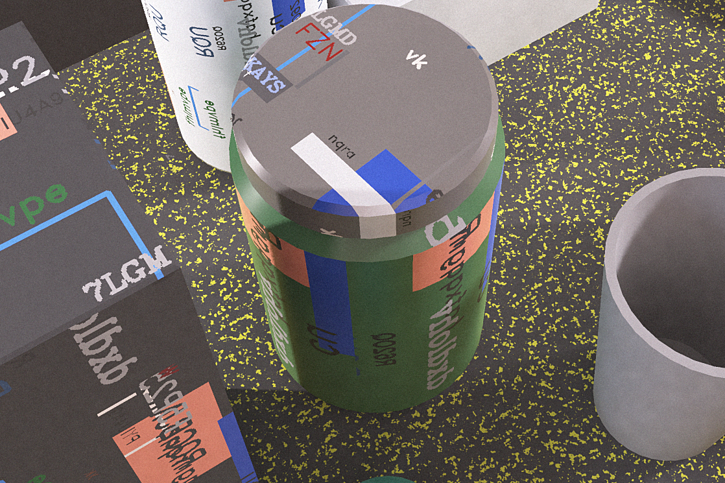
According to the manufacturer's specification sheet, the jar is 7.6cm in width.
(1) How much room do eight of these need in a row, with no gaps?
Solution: It works out to 60.8cm.
